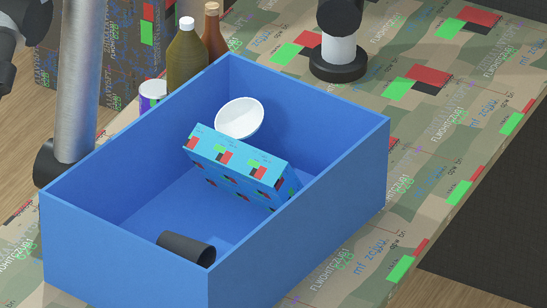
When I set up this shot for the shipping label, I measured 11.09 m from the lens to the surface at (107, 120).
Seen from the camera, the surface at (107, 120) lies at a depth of 11.09 m.
